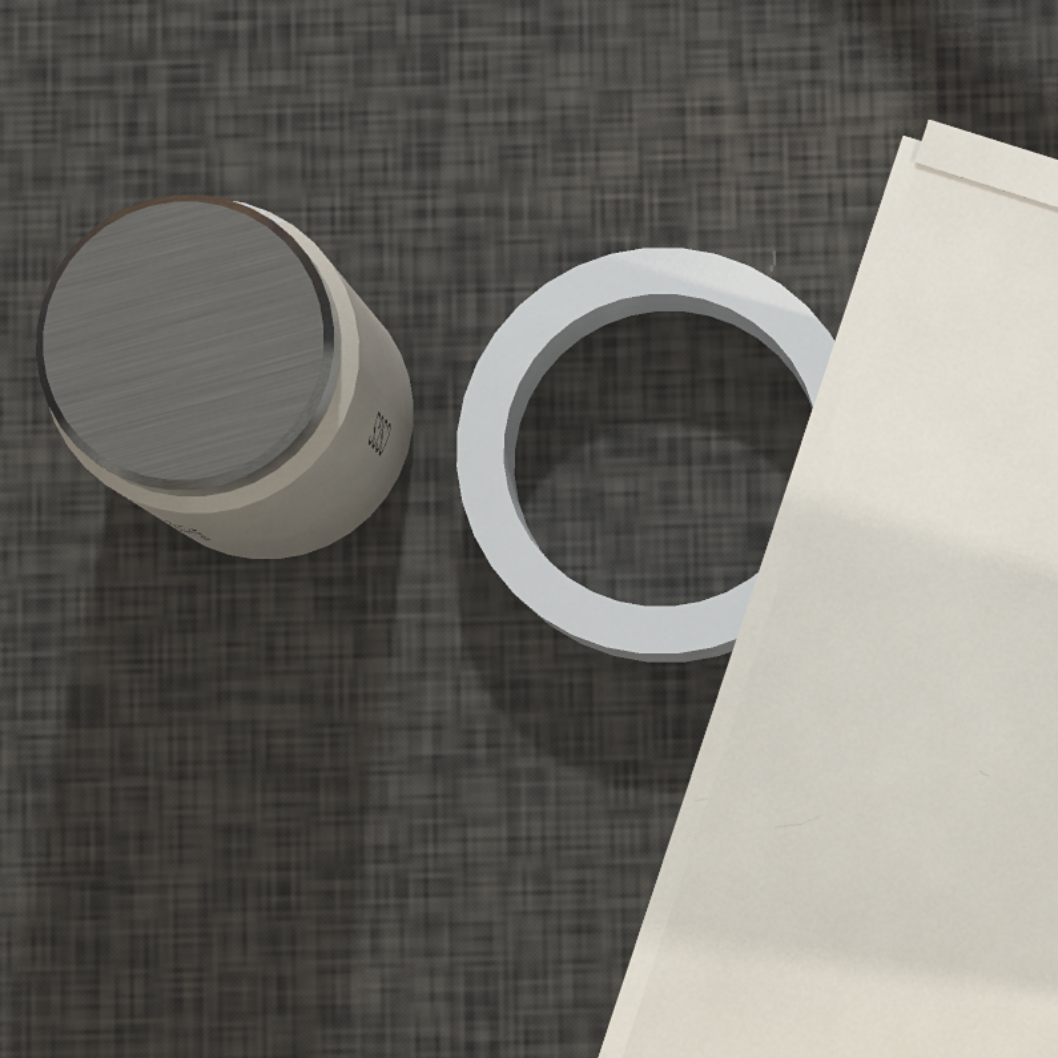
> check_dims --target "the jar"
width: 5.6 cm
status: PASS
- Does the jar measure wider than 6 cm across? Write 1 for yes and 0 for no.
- 0
